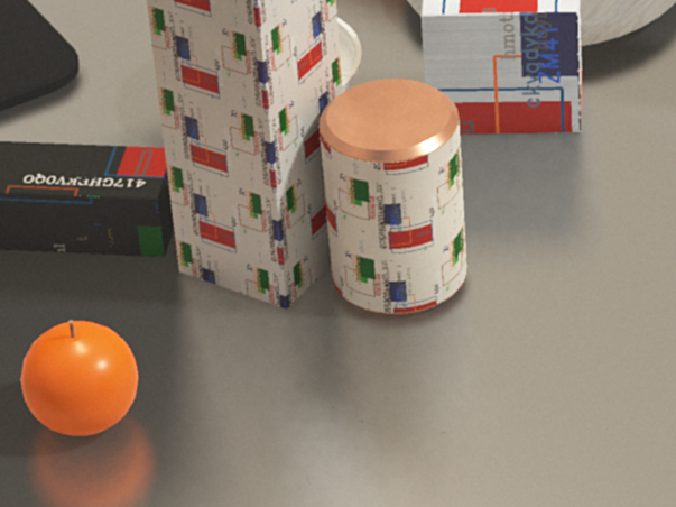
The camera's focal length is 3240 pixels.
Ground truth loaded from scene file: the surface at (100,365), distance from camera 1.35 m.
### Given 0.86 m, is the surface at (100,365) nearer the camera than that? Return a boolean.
False

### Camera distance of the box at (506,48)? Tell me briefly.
The distance from the camera to the box at (506,48) is 1.5 m.

